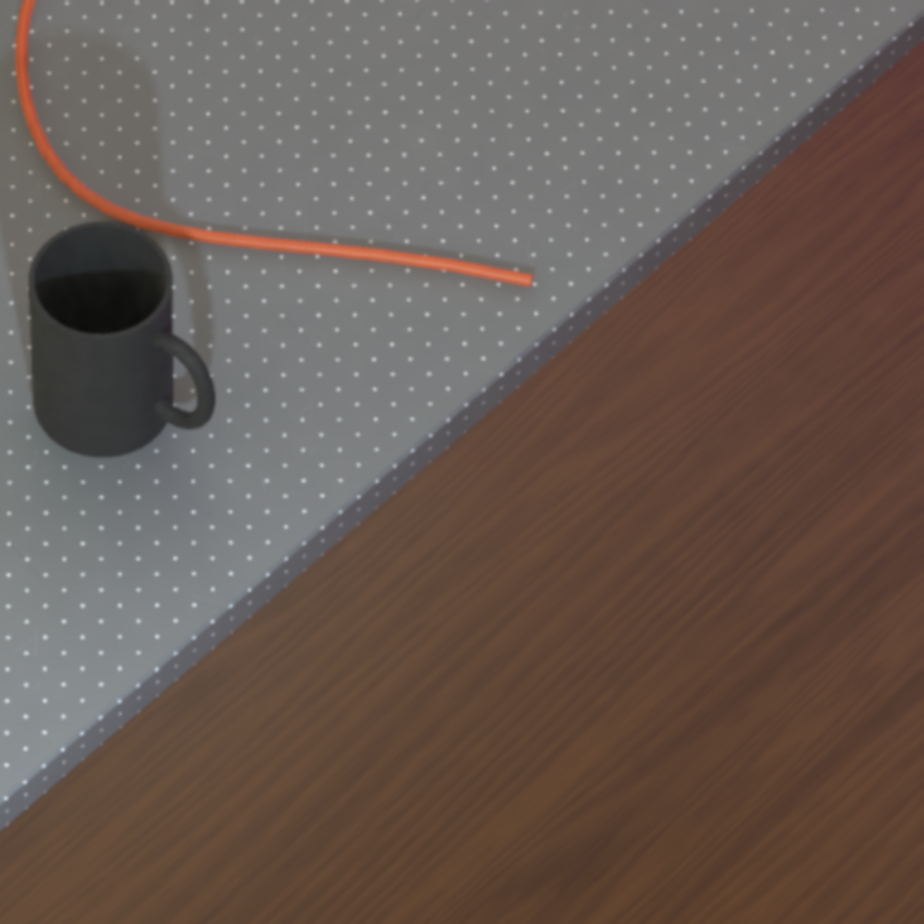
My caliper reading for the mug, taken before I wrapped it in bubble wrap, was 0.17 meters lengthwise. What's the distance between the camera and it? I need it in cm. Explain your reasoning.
Actual size = 17.0 cm (given)
Edges: (63, 231), (141, 446)
Size in pixels = √((141 - 63)² + (446 - 231)²) = 229 px
Focal length ≈ 6360 px
Depth = focal length · actual size / size in pixels = 6360 · 17.0 / 229 = 472.1 cm
